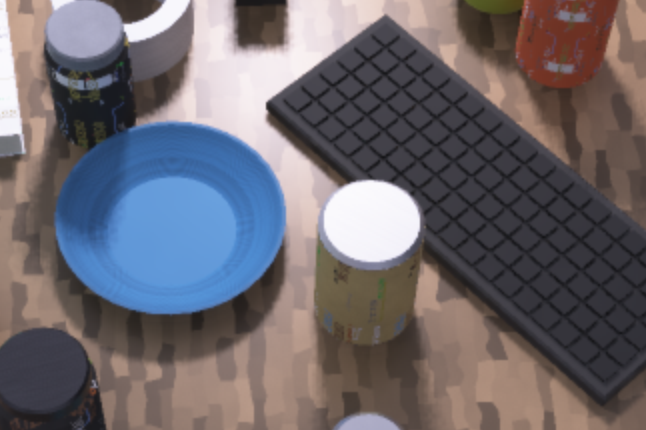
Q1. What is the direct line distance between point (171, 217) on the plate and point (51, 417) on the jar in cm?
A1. 28.3 cm

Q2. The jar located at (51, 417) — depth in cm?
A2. 107.3 cm

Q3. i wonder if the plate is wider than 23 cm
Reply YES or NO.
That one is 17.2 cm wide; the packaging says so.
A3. NO

